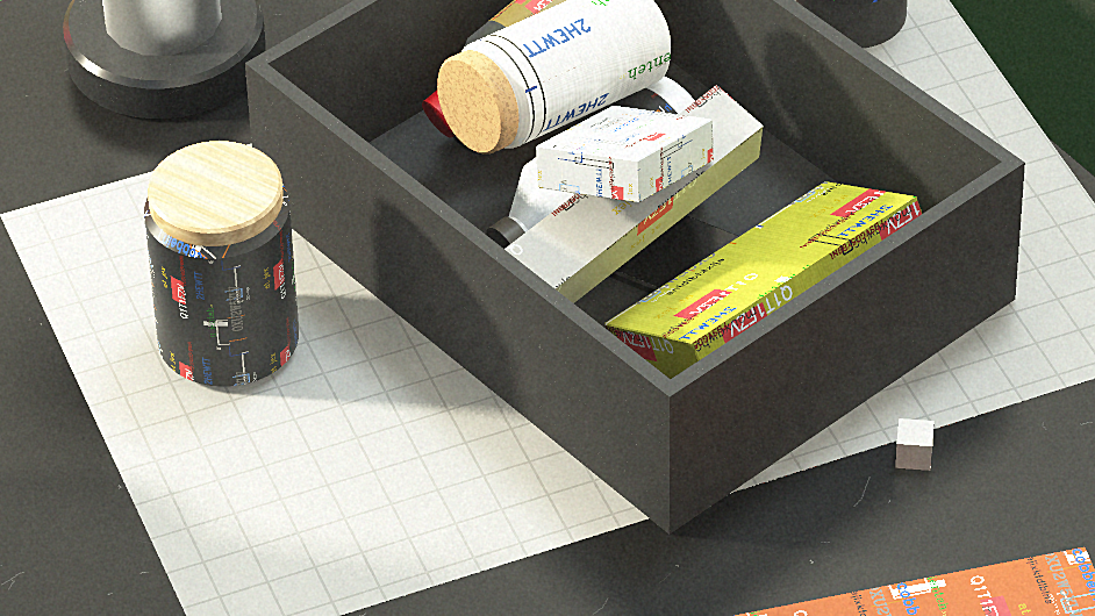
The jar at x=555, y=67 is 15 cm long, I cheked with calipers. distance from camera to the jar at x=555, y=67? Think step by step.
Physical size = 15.0 cm (as stated)
Endpoints: (444, 116), (664, 19)
Size in pixels = √((664 - 444)² + (116 - 19)²) = 240 px
Focal length ≈ 4680 px
Distance = focal length · physical size / size in pixels = 4680 · 15.0 / 240 = 292.5 cm
